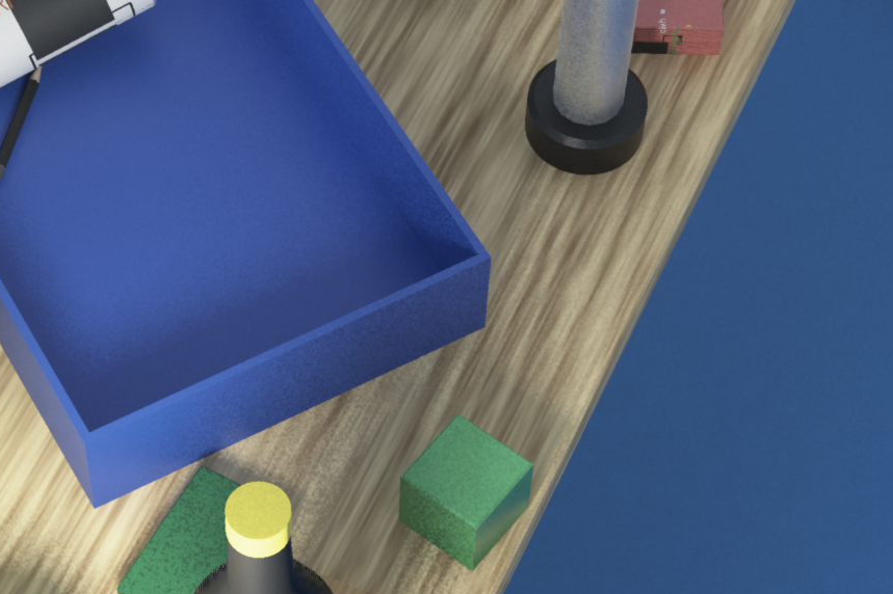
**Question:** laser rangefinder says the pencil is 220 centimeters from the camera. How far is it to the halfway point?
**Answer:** 110 centimeters.

